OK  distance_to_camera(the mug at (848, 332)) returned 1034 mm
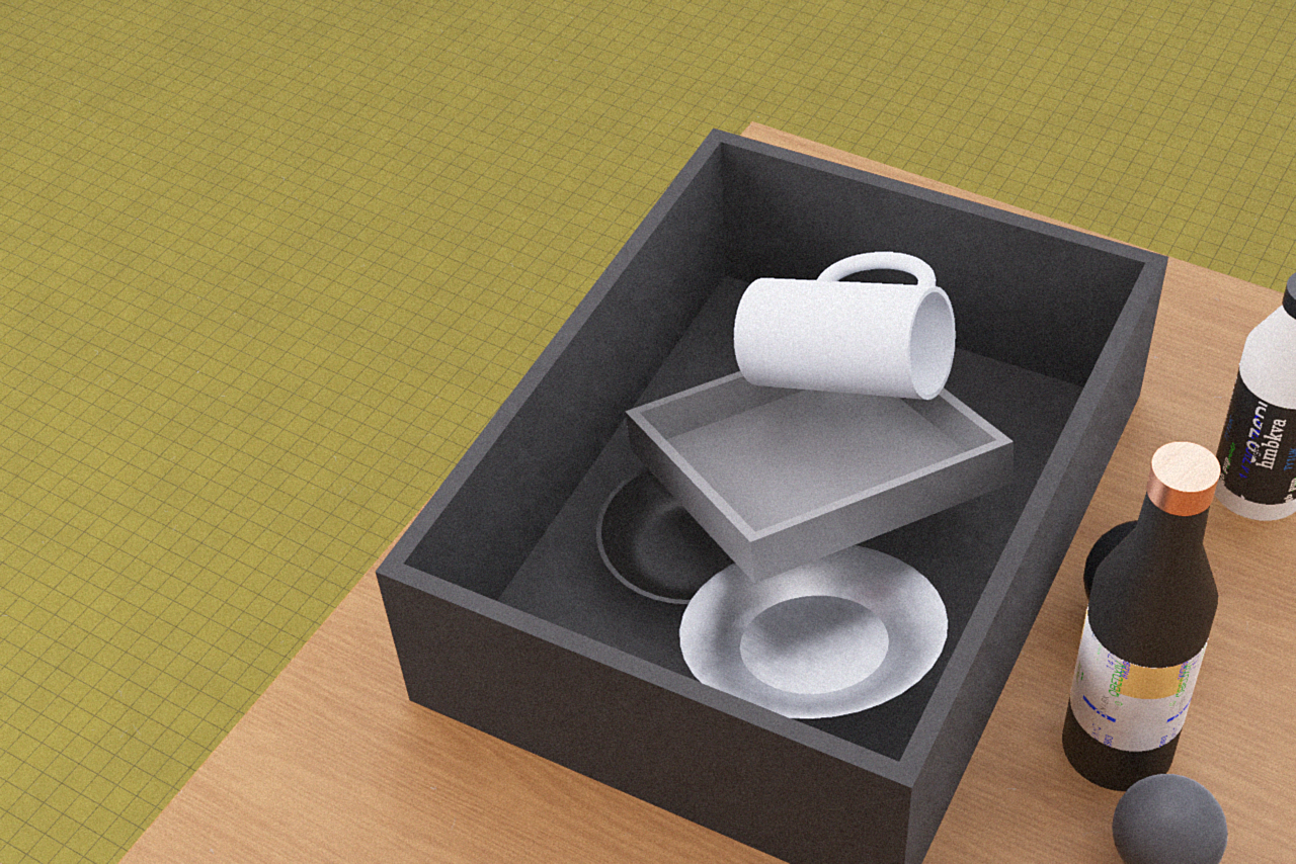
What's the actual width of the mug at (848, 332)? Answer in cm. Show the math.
Depth = 103.4 cm (your figure)
Opposite edges: (737, 311), (954, 329)
Span in pixels = √((954 - 737)² + (329 - 311)²) = 218 px
Focal length ≈ 1850 px
True span = depth × span in pixels / focal length = 103.4 × 218 / 1850 = 12.2 cm
